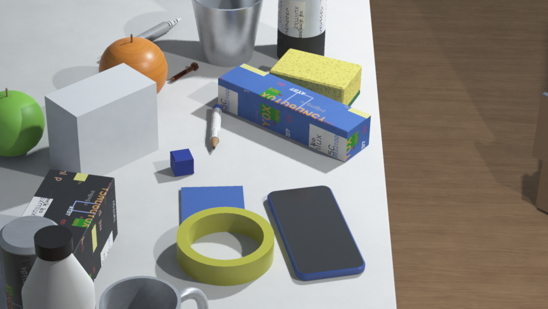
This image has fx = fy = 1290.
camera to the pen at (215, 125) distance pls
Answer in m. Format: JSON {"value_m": 1.5}
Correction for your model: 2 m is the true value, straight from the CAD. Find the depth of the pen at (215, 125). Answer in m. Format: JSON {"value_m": 2}
